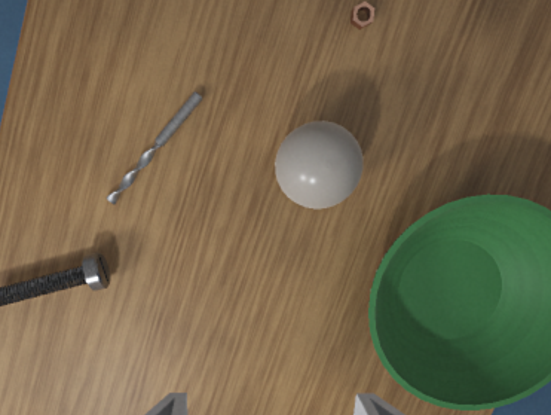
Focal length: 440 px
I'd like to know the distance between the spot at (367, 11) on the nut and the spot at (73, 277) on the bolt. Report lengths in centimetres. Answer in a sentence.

As the crow flies, the spot at (367, 11) on the nut to the spot at (73, 277) on the bolt is 19.2 cm.

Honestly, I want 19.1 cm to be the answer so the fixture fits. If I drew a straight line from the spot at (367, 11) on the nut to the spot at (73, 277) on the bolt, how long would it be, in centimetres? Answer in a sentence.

The 3D distance between the spot at (367, 11) on the nut and the spot at (73, 277) on the bolt comes to 19.2 cm.

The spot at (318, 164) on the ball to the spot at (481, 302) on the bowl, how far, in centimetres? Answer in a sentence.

The distance from the spot at (318, 164) on the ball to the spot at (481, 302) on the bowl is 12.5 cm.

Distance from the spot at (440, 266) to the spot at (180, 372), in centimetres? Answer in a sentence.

Measured in 3D, the distance from the spot at (180, 372) to the spot at (440, 266) is 15 cm.

